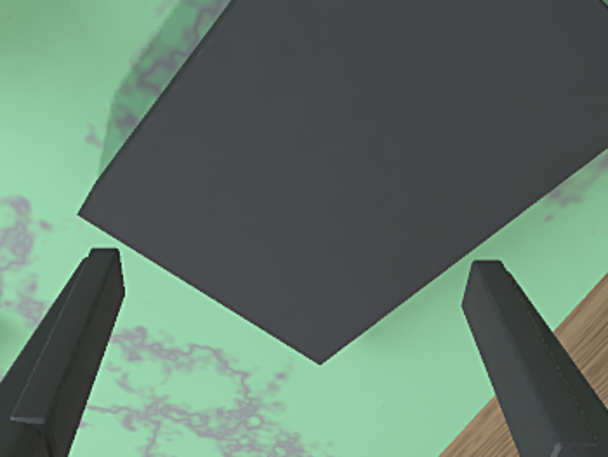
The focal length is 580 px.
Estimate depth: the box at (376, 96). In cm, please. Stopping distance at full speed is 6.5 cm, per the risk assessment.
17.5 cm

